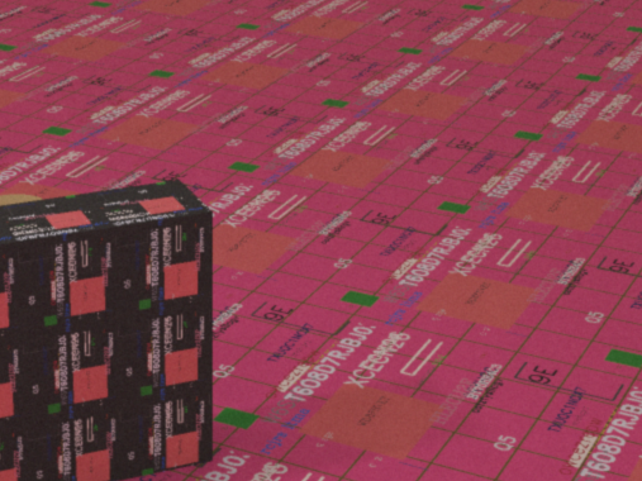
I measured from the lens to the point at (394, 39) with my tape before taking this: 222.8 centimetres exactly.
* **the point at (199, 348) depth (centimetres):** 118
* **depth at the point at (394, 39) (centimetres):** 222.8
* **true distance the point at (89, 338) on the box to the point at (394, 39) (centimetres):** 117.3
